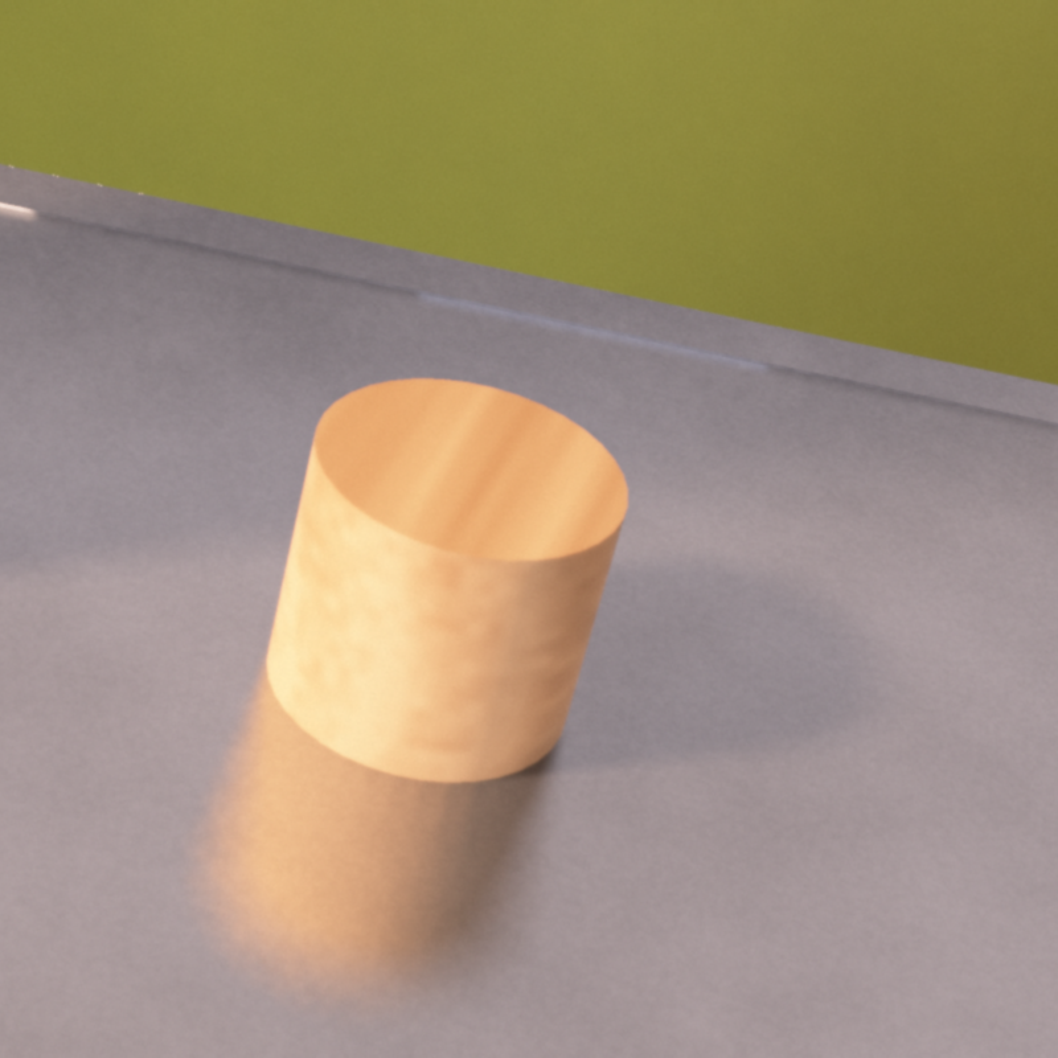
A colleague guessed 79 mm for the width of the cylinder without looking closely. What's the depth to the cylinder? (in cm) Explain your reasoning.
Real size ≈ 3.1 cm
Edge pixels: (293, 538), (592, 623)
Size in pixels = √((592 - 293)² + (623 - 538)²) = 311 px
Focal length ≈ 3060 px
Distance = focal length · real size / size in pixels = 3060 · 3.1 / 311 = 30.5 cm
